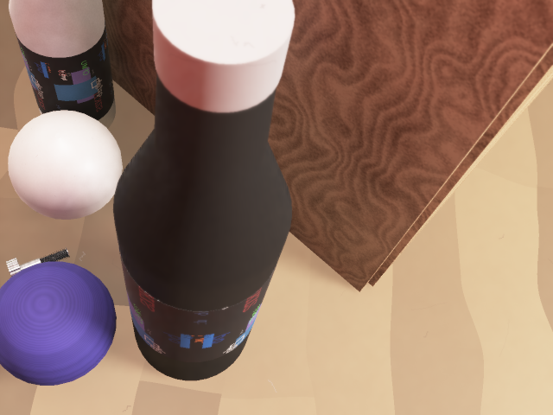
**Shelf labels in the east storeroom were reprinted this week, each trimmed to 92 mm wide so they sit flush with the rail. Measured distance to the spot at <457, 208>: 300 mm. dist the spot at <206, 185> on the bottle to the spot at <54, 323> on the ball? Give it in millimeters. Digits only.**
105

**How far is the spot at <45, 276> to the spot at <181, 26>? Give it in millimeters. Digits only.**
141

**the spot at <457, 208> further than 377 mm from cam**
no

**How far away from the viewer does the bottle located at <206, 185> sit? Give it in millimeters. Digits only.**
132

